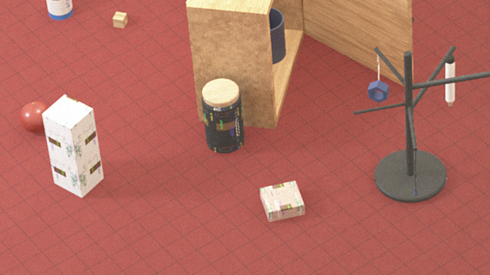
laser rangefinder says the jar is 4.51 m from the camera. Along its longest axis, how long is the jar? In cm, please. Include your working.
Distance = 451.0 cm (from the question)
Edge pixels: (219, 78), (226, 153)
Apparent size = sqrt((226 - 219)^2 + (153 - 78)^2) = 75 px
Focal length ≈ 2150 px
Physical size = distance * apparent size / focal length = 451.0 * 75 / 2150 = 15.7 cm
